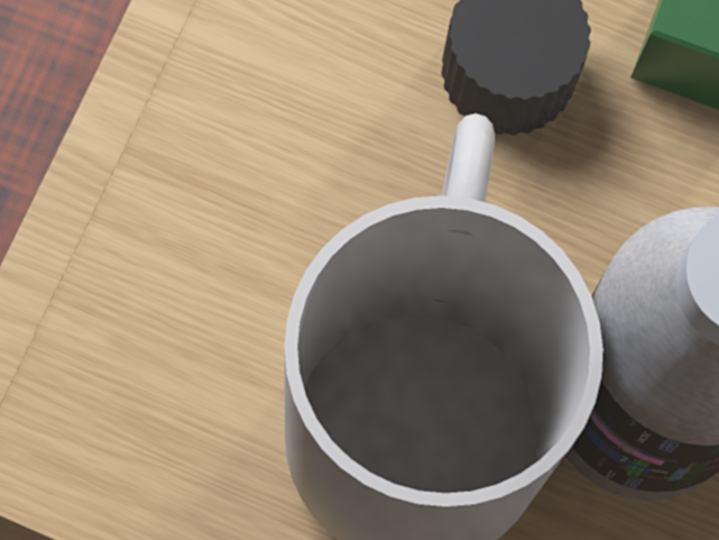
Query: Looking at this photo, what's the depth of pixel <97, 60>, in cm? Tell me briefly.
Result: 100.7 cm.
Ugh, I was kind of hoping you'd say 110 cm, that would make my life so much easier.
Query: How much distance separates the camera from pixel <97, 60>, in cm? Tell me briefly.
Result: Roughly 100.7 cm.
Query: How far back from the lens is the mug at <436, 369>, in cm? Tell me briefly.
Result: Somewhere near 59.6 cm.
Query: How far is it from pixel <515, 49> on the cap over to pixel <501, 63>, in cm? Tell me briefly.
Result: It comes to 0.6 cm.
